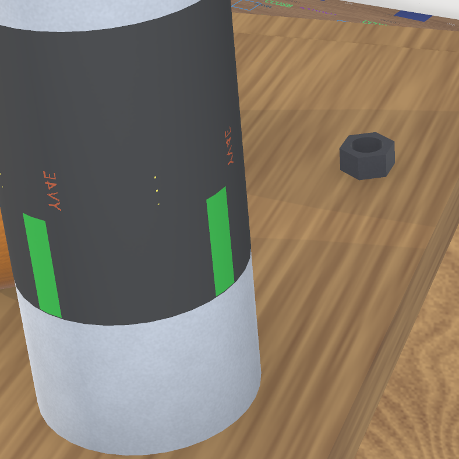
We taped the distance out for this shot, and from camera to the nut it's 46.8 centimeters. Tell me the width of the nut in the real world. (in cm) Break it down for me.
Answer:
Depth = 46.8 cm (your figure)
Edges: (339, 158), (394, 154)
Span in pixels = sqrt((394 - 339)**2 + (158 - 154)**2) = 55 px
Focal length ~ 1430 px
Real span = depth * span in pixels / focal length = 46.8 * 55 / 1430 = 1.8 cm
